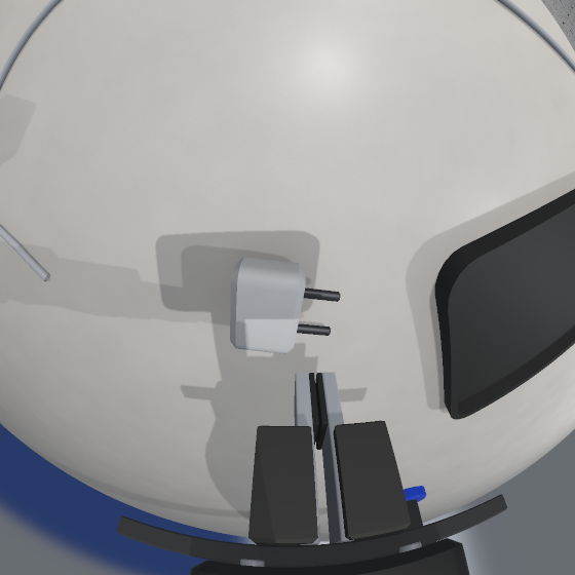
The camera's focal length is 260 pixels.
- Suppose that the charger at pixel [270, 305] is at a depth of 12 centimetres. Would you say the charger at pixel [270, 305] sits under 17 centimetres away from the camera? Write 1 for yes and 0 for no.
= 1
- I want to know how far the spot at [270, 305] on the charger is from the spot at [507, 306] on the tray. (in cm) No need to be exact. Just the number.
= 18
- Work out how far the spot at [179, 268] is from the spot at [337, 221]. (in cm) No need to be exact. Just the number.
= 9
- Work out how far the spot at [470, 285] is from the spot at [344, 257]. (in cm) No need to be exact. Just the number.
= 9
